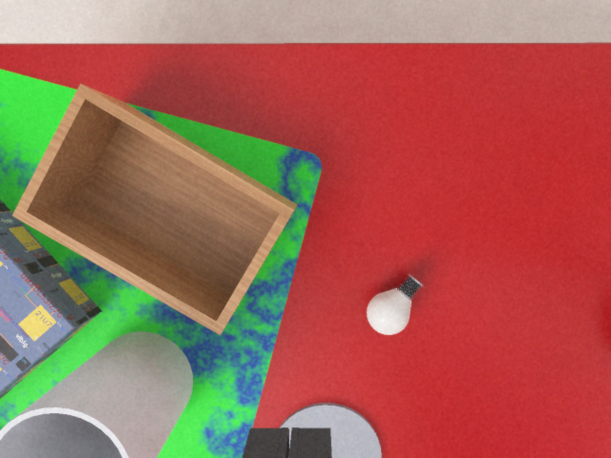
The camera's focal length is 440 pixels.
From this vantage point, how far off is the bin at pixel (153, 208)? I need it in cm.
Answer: 32.5 centimeters
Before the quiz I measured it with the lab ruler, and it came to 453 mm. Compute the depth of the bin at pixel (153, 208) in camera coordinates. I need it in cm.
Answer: 45.3 centimeters
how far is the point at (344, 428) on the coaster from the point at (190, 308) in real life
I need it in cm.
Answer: 22.6 centimeters
